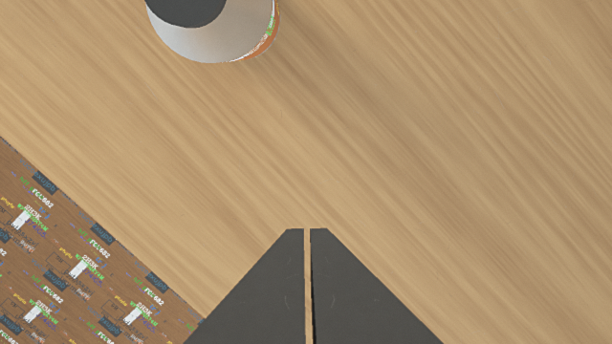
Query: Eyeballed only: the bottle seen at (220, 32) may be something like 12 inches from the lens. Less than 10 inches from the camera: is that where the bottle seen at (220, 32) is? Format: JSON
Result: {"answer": true}
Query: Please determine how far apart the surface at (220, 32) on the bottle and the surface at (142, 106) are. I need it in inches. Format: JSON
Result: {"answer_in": 6.6}
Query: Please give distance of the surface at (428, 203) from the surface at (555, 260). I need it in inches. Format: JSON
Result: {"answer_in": 4.5}
